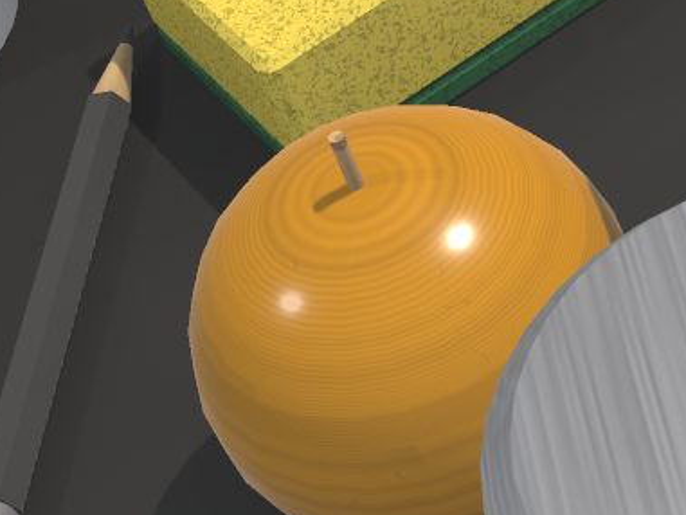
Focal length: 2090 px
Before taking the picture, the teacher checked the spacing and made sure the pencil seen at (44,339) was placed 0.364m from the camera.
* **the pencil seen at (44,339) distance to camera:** 0.364m.
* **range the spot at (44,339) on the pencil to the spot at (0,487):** 0.032m.
